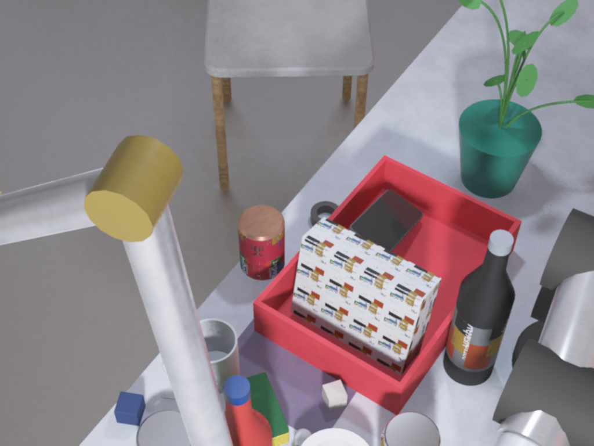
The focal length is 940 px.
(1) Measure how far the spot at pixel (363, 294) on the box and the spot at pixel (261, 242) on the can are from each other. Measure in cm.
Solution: 19.2cm
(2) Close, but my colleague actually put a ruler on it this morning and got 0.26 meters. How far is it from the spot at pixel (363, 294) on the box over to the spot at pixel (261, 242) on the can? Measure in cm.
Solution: 26cm
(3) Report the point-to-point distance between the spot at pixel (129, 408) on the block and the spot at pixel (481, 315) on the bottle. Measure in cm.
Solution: 69.4cm
